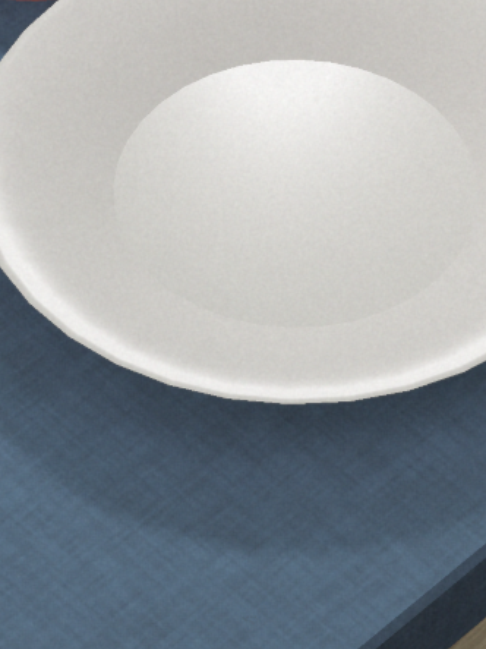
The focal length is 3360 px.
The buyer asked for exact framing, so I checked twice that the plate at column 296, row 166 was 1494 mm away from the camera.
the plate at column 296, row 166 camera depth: 1494 mm
